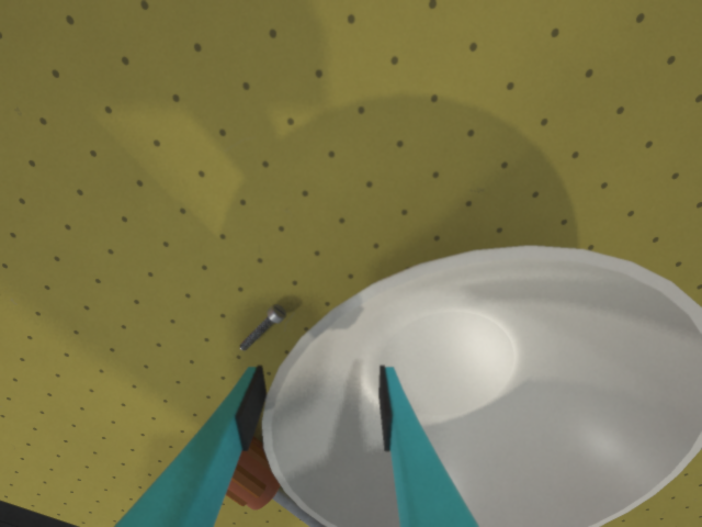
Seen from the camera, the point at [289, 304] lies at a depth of 116 mm.
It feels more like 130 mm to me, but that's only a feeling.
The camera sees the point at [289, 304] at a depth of 116 mm.
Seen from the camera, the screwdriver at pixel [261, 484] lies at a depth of 134 mm.
